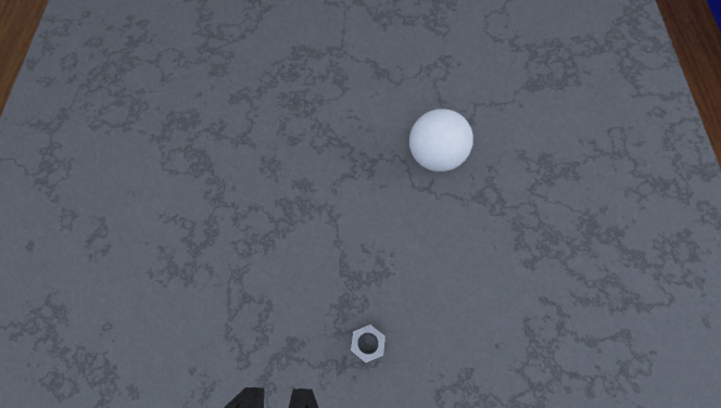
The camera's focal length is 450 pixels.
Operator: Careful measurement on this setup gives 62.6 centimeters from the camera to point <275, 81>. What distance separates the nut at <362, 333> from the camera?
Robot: Approx. 46.1 centimeters.
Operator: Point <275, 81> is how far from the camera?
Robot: 62.6 centimeters.
